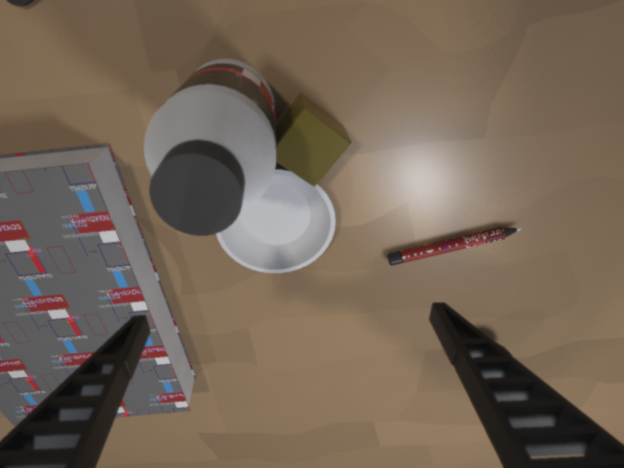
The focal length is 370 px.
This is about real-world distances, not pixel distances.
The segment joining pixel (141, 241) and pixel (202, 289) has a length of 5.9 cm.
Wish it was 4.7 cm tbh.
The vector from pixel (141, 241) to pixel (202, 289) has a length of 5.9 cm.
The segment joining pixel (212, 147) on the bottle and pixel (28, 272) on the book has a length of 18.5 cm.
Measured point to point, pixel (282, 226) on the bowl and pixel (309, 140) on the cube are 7.6 cm apart.
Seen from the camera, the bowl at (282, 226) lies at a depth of 25.3 cm.
